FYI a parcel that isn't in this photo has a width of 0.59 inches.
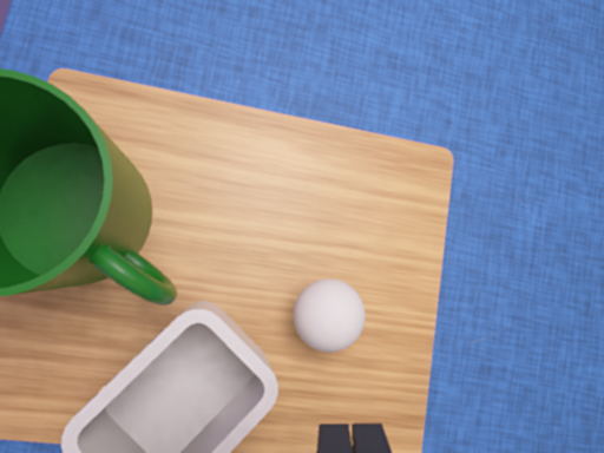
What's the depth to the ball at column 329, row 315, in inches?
9 inches
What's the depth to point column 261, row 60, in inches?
11 inches
